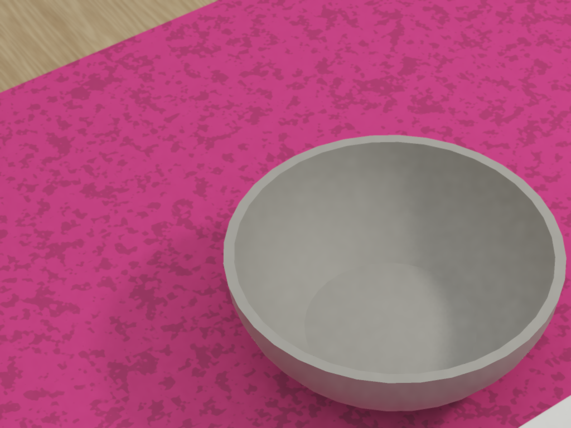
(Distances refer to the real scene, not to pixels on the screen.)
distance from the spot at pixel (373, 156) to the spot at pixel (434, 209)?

roughly 25 millimeters

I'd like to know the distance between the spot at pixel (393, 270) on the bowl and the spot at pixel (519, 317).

roughly 45 millimeters

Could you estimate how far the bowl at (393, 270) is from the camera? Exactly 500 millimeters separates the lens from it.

500 millimeters

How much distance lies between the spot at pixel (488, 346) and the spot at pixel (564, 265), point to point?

roughly 35 millimeters

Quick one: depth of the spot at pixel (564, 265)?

roughly 457 millimeters

